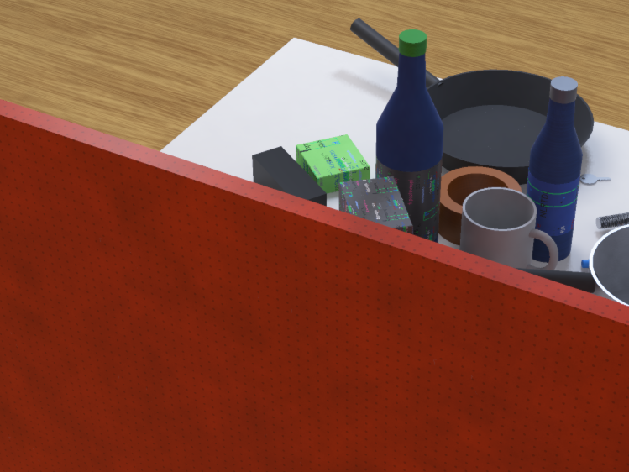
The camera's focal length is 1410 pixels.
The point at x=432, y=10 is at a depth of 3768 mm.
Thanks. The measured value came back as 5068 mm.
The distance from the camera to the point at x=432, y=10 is 5068 mm.
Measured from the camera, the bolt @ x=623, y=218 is 2329 mm away.
